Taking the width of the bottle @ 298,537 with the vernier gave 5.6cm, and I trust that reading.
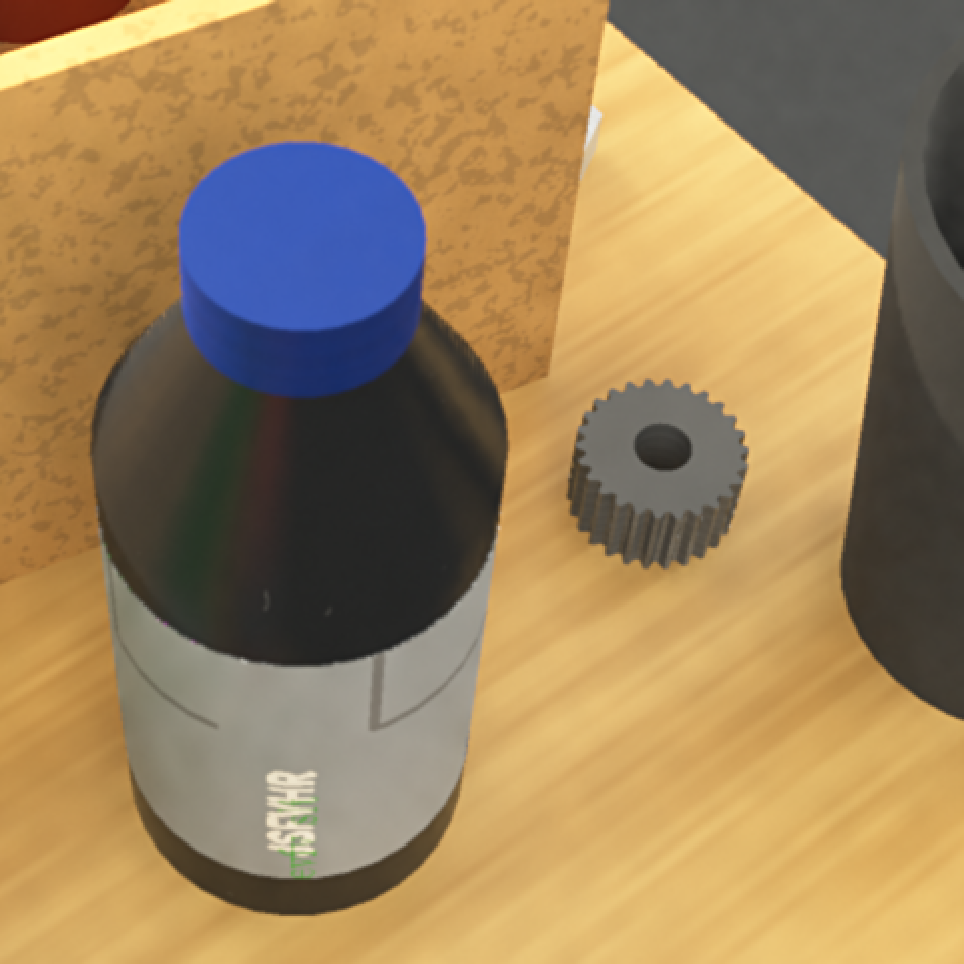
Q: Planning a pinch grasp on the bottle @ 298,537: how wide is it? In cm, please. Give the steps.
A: Actual size = 5.6 cm (given)
There's nothing to calculate: the width is 5.6 cm.
